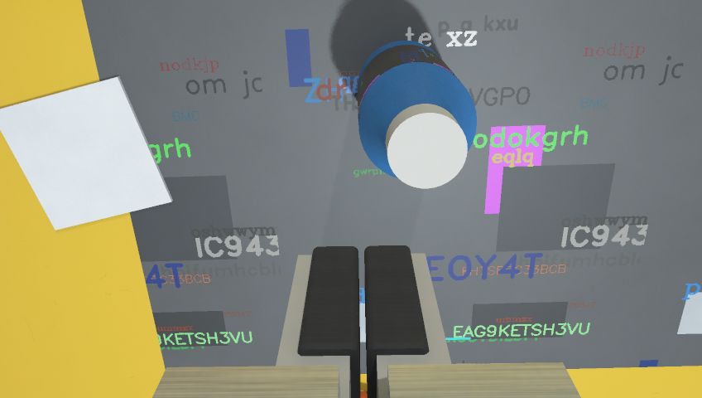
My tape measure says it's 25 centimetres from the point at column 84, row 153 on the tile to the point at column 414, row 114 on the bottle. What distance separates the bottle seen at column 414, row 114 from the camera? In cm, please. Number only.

23

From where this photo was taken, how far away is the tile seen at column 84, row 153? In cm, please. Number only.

36.7

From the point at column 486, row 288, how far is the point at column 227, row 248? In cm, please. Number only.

20

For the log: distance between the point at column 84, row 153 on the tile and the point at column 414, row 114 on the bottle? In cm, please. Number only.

25

